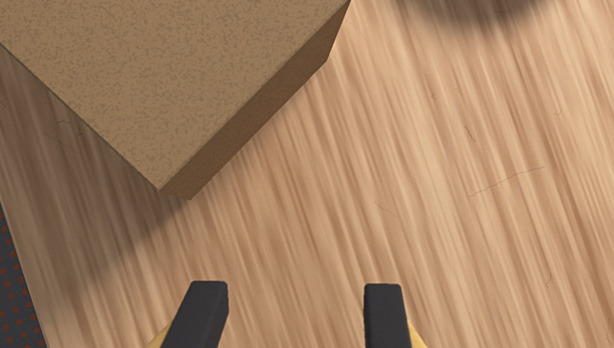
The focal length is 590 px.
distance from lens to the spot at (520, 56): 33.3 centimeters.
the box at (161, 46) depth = 21.9 centimeters.
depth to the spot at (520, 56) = 33.3 centimeters.
